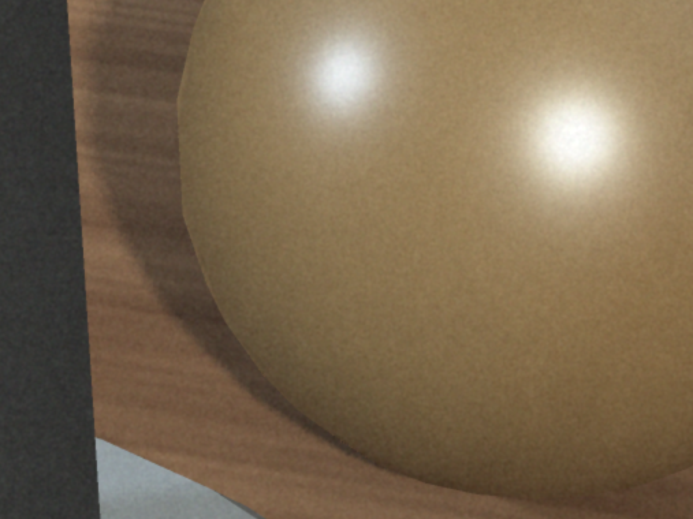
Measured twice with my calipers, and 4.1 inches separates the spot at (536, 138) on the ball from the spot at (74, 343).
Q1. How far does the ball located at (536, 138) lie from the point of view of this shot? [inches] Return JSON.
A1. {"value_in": 14.7}

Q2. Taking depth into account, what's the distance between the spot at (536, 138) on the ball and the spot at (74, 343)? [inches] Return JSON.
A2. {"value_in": 4.1}

